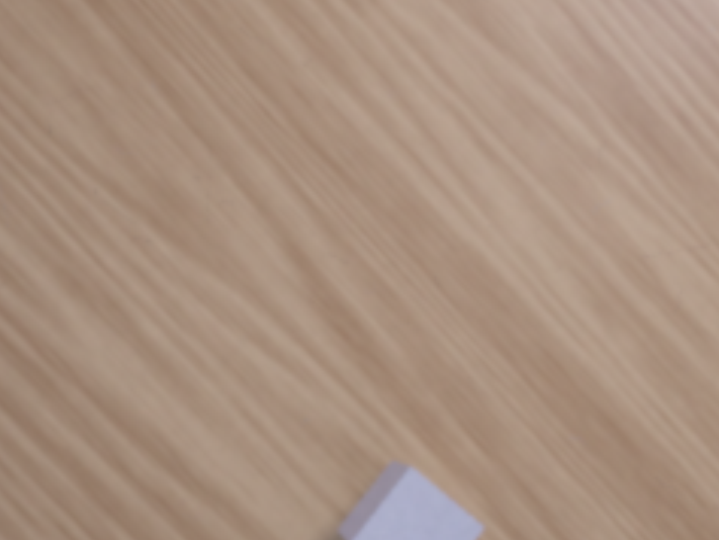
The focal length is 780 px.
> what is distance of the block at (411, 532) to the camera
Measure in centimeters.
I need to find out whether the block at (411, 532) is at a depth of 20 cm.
19.1
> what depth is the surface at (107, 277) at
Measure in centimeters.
21.5
